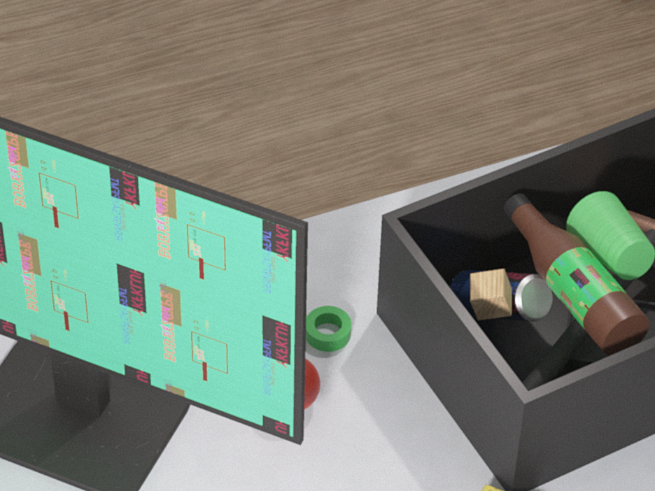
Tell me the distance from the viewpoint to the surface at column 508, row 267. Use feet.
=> ~8.7 feet
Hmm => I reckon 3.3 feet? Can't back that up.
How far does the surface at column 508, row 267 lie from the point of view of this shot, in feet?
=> ~8.7 feet
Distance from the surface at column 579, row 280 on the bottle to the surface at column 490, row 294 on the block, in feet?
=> ~0.3 feet
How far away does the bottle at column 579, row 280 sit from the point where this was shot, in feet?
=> ~8 feet
